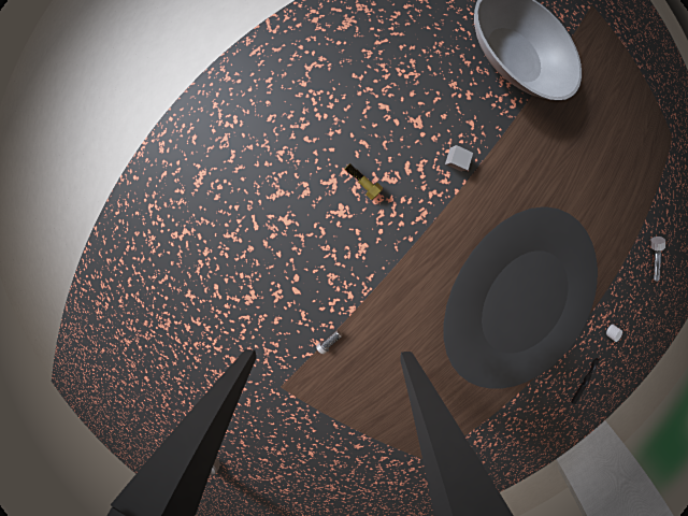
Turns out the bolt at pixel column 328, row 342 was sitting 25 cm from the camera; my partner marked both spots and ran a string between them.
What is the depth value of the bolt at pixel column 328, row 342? 25 cm.
